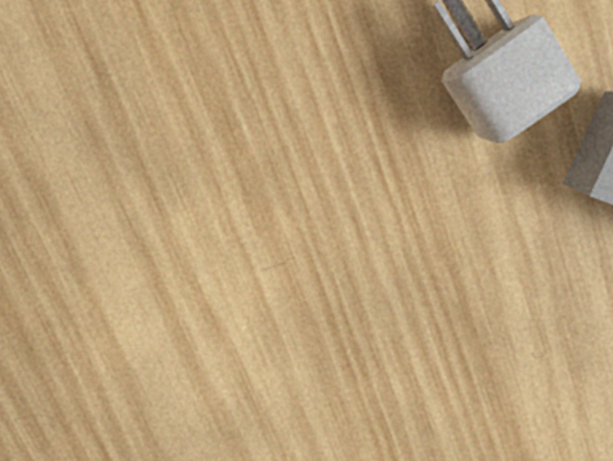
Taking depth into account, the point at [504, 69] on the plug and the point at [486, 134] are 2 cm apart.
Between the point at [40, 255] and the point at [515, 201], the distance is 15 cm.
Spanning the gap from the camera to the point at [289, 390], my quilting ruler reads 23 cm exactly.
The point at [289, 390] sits 23 cm from the camera.
